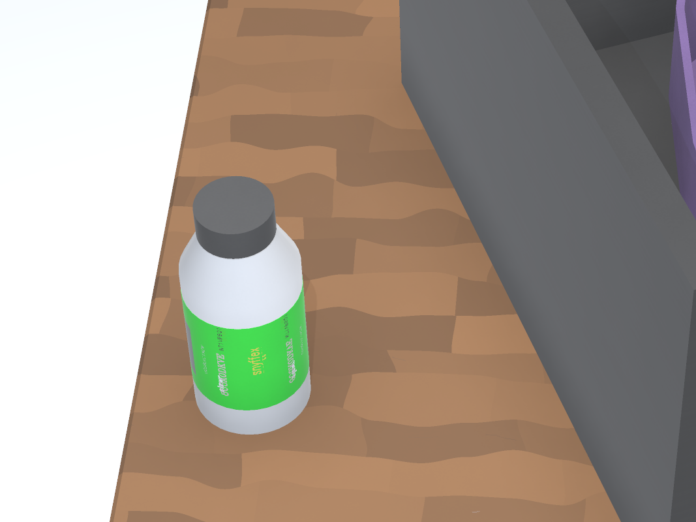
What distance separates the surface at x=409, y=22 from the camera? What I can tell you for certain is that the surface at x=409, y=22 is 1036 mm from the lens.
1036 mm
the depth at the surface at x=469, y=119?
976 mm
